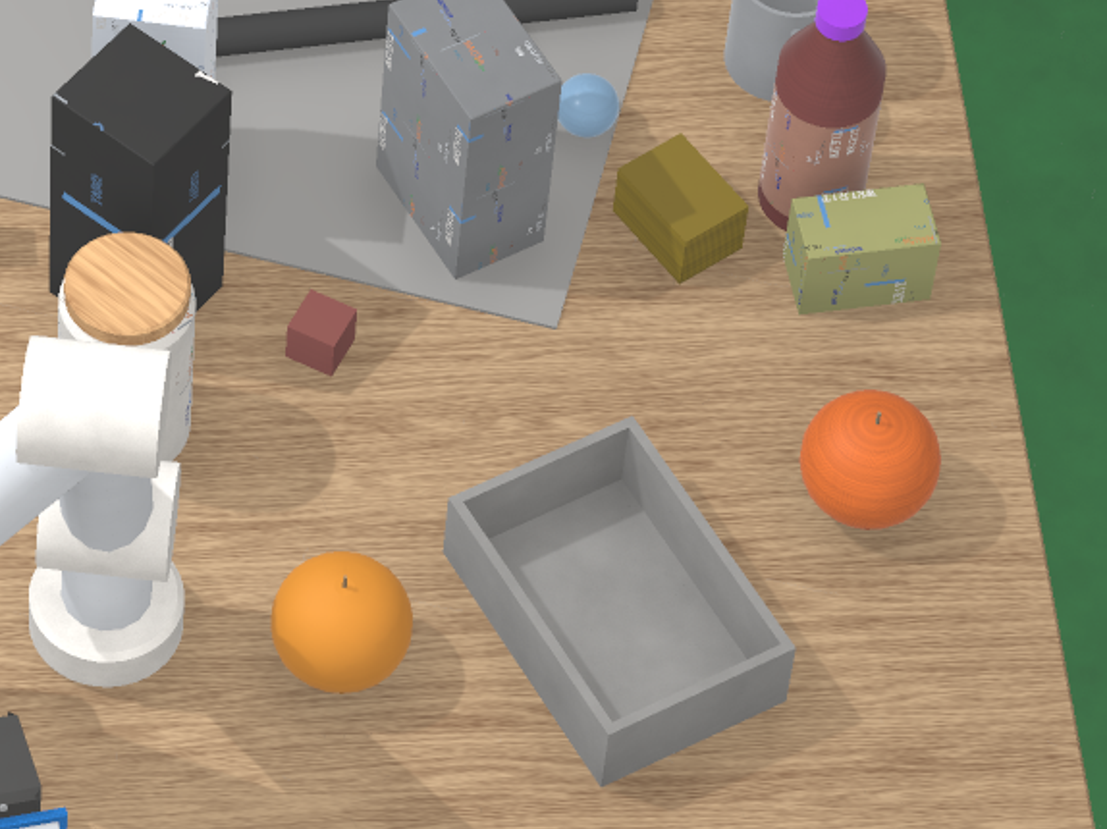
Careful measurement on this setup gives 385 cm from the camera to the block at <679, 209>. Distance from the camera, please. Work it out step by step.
Depth ≈ 385.0 cm, as given
No estimate is needed, so the answer is 385.0 cm.
